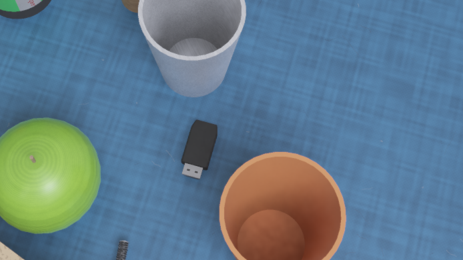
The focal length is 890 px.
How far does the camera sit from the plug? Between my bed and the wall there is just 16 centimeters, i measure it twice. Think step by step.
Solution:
Real span ≈ 2.0 cm
Edge pixels: (185, 146), (211, 153)
Apparent span = √((211 - 185)² + (153 - 146)²) = 27 px
Depth = focal length × real span / apparent span = 890 × 2.0 / 27 = 65.9 cm
